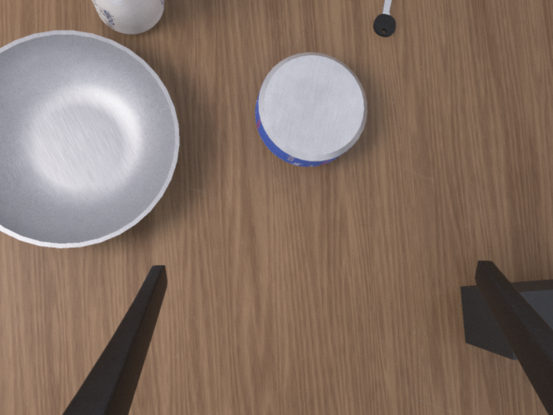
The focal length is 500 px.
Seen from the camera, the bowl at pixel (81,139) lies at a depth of 15.1 inches.
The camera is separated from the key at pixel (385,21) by 16.9 inches.
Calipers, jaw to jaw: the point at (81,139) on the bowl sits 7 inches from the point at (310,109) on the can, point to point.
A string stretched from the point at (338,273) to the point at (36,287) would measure 9.2 inches.
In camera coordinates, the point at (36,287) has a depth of 14.9 inches.
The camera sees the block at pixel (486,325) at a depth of 15.2 inches.
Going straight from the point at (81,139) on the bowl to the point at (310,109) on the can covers 7 inches.
